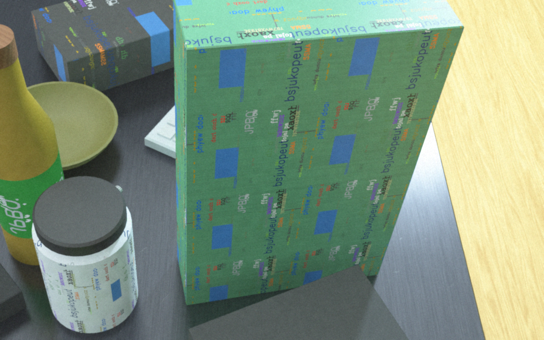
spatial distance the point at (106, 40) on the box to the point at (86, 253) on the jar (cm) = 32.9
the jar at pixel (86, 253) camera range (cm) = 52.2
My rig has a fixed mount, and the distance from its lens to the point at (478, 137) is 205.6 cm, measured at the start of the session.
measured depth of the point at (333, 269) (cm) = 65.2
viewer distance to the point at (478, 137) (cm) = 205.6
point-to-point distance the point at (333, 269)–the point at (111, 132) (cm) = 26.8
